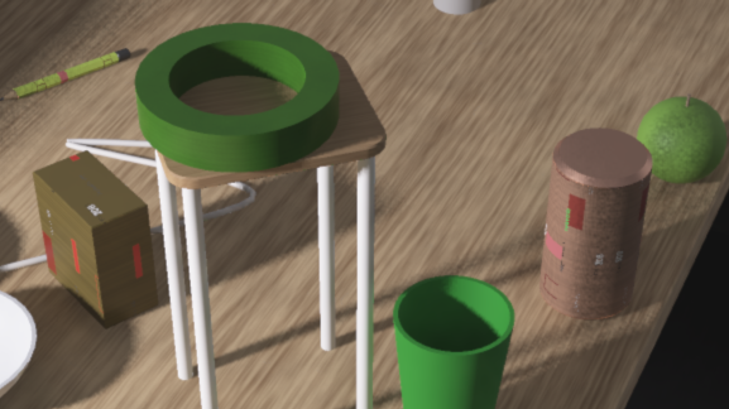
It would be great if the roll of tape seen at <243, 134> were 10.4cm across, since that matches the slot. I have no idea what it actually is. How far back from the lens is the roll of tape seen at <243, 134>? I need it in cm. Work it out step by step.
Real span ≈ 11.0 cm
Edges: (136, 101), (338, 94)
Span in pixels = √((338 − 136)² + (101 − 94)²) = 202 px
Focal length ≈ 1620 px
Distance from the camera = focal length × real span / span in pixels = 1620 × 11.0 / 202 = 88.2 cm
